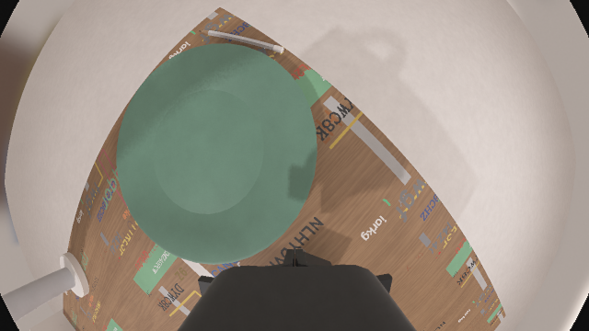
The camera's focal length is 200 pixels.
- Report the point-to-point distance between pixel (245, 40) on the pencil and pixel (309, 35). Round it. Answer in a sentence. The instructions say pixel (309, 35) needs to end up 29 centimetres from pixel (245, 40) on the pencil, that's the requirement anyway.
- Pixel (245, 40) on the pencil and pixel (309, 35) are 93 centimetres apart.
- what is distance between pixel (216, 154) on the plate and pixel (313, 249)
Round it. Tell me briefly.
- Straight-line distance, pixel (216, 154) on the plate to pixel (313, 249): 13 centimetres.
